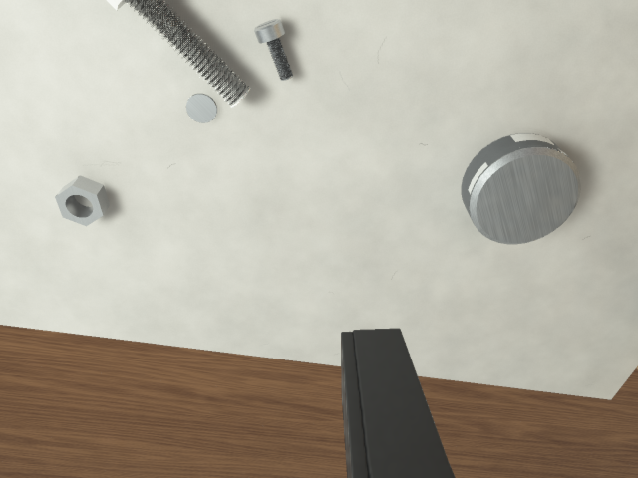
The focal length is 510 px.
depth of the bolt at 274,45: 34.3 cm
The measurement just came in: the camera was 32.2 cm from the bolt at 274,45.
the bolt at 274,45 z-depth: 32.2 cm
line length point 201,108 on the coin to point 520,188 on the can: 22.9 cm
